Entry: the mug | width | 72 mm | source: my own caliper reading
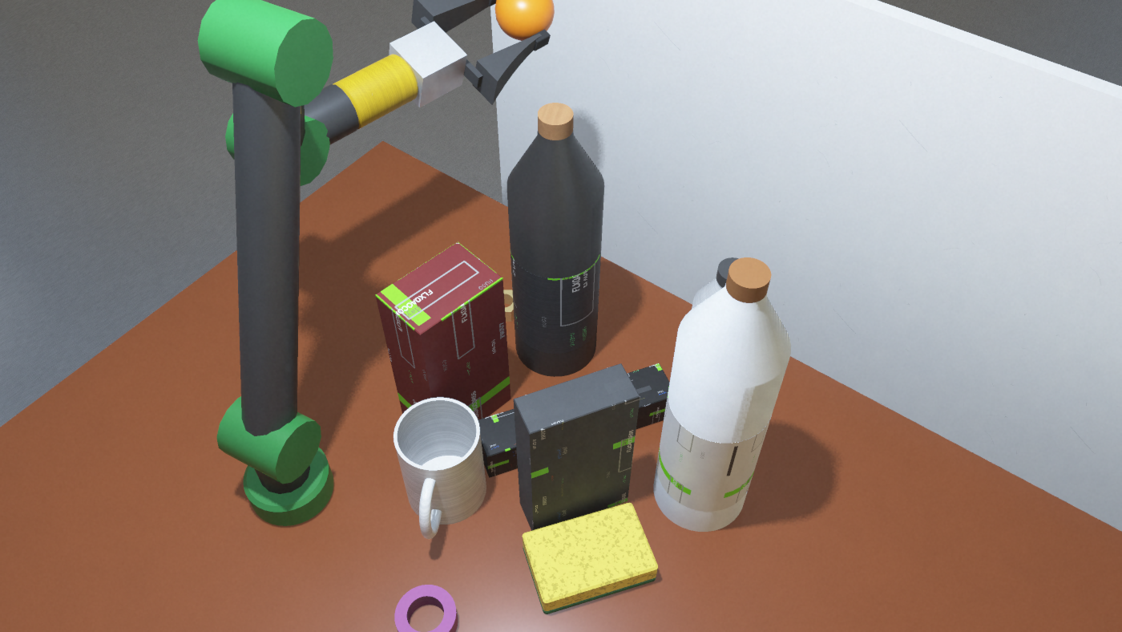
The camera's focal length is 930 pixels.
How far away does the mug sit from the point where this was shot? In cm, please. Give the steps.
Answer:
Actual span ≈ 7.2 cm (given)
Edge pixels: (402, 475), (481, 455)
Span in pixels = √((481 - 402)² + (475 - 455)²) = 81 px
Depth = focal length · actual span / span in pixels = 930 · 7.2 / 81 = 82.7 cm
